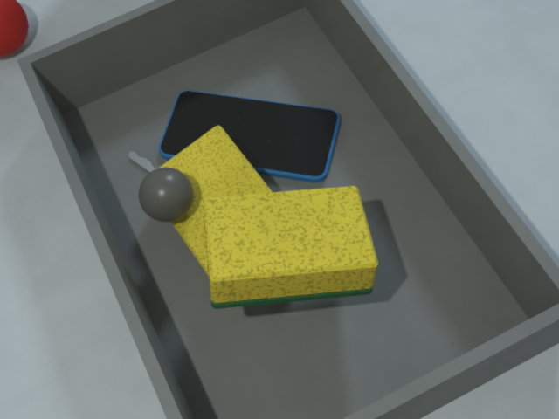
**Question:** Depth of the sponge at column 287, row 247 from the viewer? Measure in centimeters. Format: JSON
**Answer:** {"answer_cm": 48}

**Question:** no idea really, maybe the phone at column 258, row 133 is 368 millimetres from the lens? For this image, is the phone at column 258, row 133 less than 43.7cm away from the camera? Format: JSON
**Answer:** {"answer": false}

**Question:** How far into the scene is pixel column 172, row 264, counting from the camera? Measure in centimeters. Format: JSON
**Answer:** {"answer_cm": 58.3}

